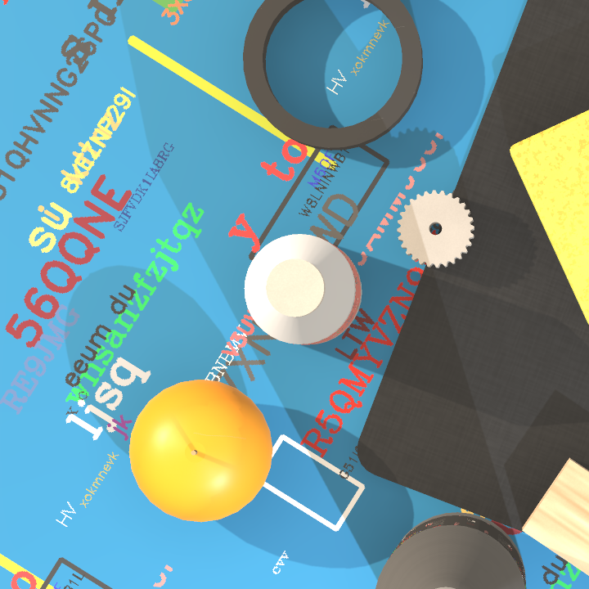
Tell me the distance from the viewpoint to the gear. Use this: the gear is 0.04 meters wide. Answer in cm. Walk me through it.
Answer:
Real size = 4.0 cm (given)
Endpoints: (403, 241), (468, 216)
Apparent size = sqrt((468 - 403)**2 + (241 - 216)**2) = 70 px
Focal length ~ 3670 px
Distance from the camera = focal length * real size / apparent size = 3670 * 4.0 / 70 = 209.7 cm
